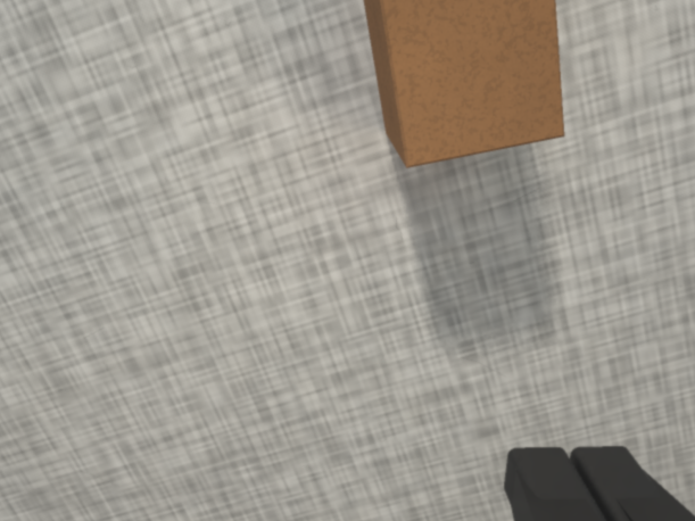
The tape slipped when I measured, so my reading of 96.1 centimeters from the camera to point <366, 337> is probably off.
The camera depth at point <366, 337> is 27.4 centimeters.
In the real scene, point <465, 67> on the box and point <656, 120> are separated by 12.1 centimeters, point to point.
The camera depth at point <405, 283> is 26.6 centimeters.
